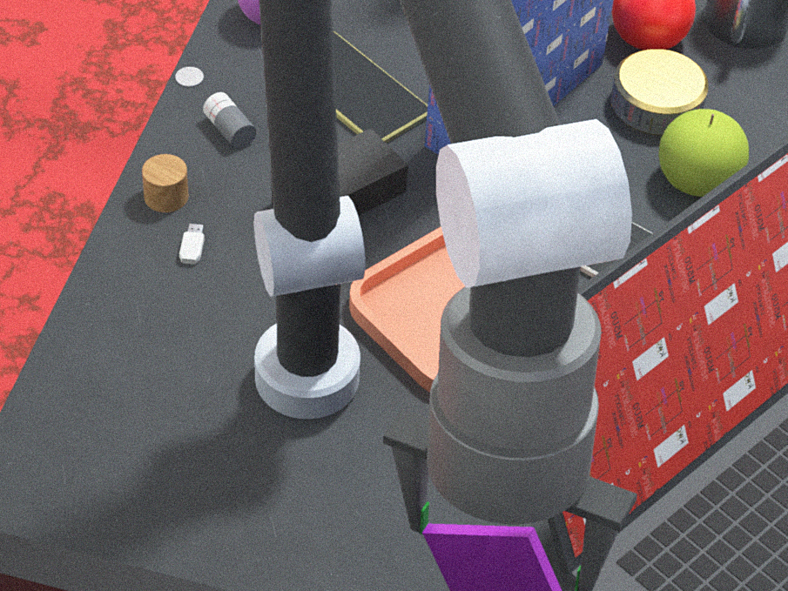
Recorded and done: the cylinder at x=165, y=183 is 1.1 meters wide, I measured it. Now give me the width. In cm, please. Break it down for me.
1.1 meters can't be right, so I'll go by the picture.
Distance from the camera ≈ 157.8 cm
Edges: (142, 184), (186, 182)
Apparent size = √((186 − 142)² + (184 − 182)²) = 44 px
Focal length ≈ 1850 px
Physical size = distance from the camera × apparent size / focal length = 157.8 × 44 / 1850 = 3.8 cm
